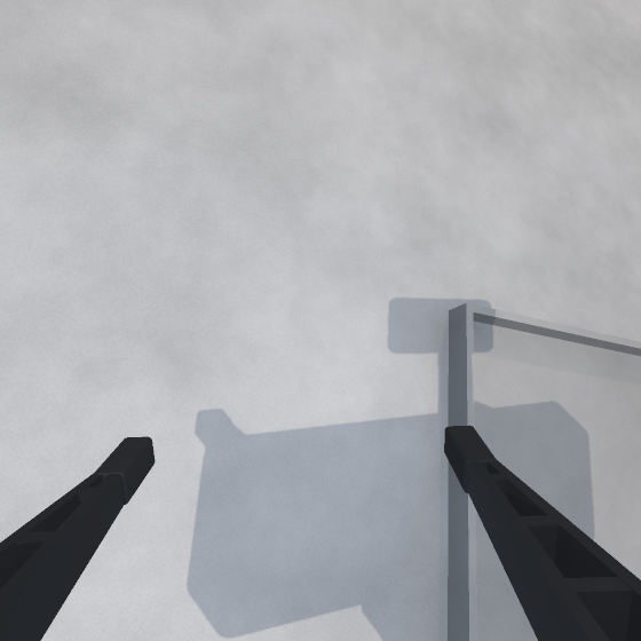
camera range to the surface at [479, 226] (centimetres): 26.2
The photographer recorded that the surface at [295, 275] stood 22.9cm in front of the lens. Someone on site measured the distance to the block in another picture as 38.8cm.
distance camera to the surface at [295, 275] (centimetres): 22.9
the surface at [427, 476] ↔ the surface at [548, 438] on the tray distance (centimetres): 8.1
